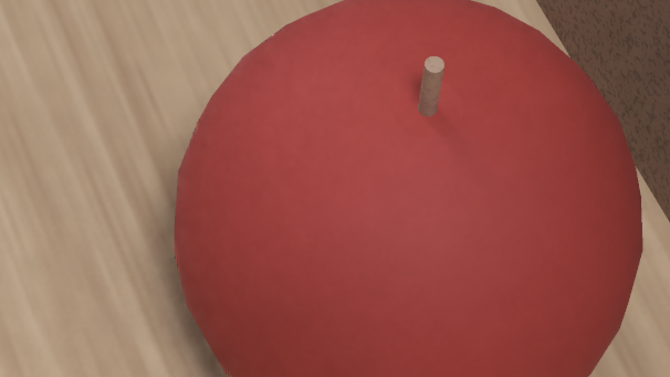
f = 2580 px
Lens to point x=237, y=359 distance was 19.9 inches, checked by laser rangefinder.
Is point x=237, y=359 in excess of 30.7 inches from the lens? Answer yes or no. No
